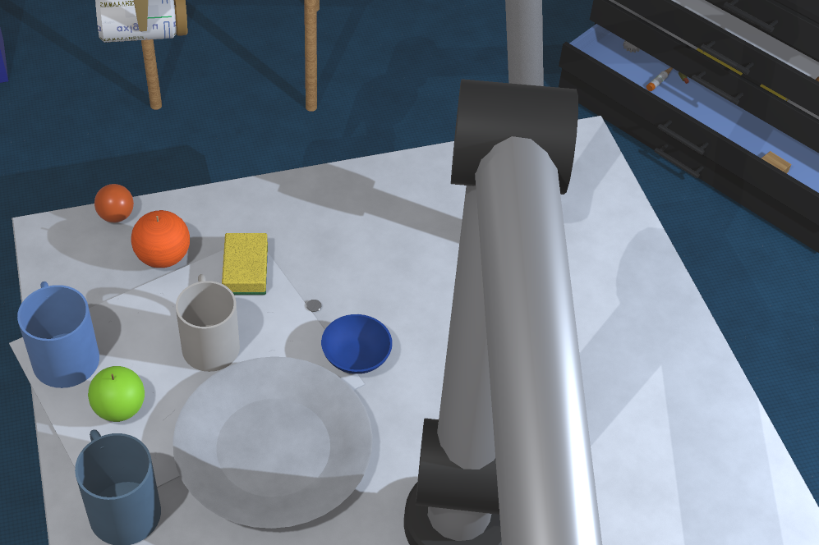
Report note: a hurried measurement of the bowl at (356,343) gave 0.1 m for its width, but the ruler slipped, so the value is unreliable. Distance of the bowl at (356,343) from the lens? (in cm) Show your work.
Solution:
True size ≈ 8.6 cm
Opposite edges: (334, 321), (379, 365)
Size in the image = √((379 − 334)² + (365 − 321)²) = 63 px
Focal length ≈ 1250 px
Distance = focal length × true size / size in the image = 1250 × 8.6 / 63 = 170.6 cm
